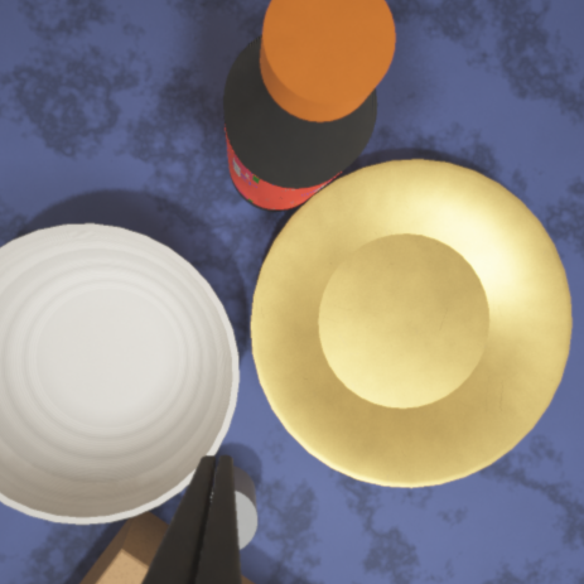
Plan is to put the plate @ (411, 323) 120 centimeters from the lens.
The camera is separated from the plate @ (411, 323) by 25.4 centimeters.
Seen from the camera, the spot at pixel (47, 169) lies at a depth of 22.6 centimeters.
